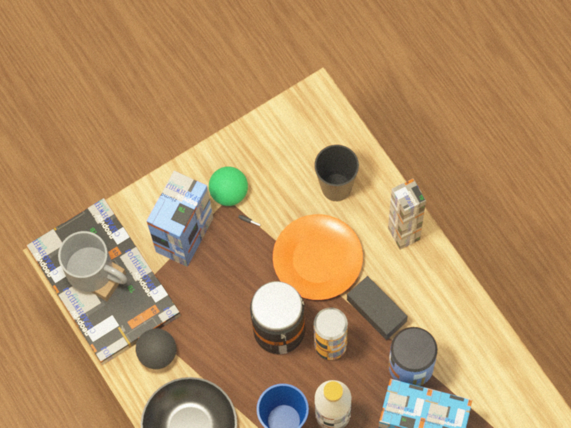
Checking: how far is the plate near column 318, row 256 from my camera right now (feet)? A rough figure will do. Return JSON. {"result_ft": 10}
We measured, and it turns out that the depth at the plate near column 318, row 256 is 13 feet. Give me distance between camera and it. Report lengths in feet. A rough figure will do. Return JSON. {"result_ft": 13}
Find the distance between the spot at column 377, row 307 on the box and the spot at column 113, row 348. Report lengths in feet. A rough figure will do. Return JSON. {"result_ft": 2}
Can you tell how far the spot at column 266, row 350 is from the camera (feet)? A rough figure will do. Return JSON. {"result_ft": 13}
